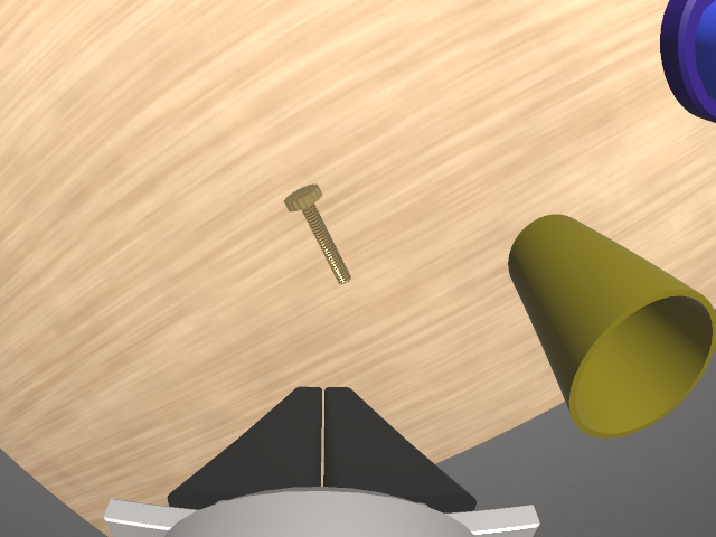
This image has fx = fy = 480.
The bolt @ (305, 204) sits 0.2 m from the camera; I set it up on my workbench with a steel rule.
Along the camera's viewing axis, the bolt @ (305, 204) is 0.2 m out.
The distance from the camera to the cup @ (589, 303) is 0.156 m.
